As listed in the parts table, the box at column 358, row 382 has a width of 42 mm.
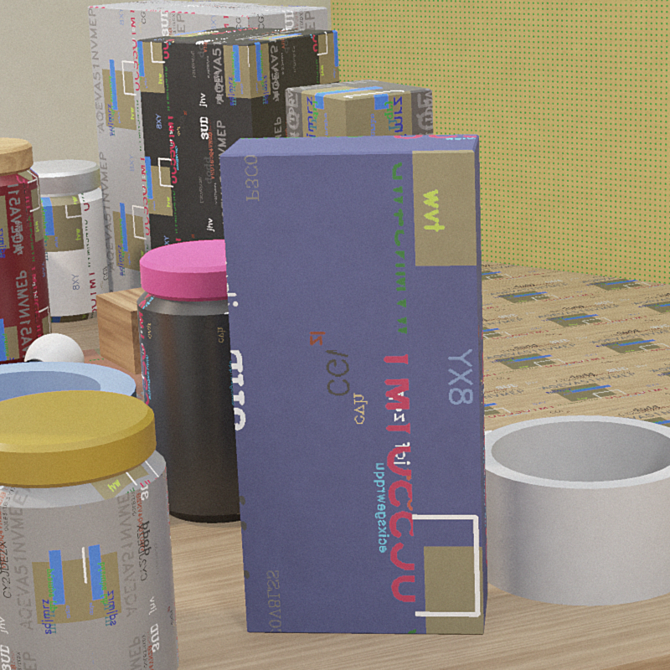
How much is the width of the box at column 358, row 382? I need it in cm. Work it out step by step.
Actual span ≈ 4.2 cm, as given
Answer: 4.2 cm
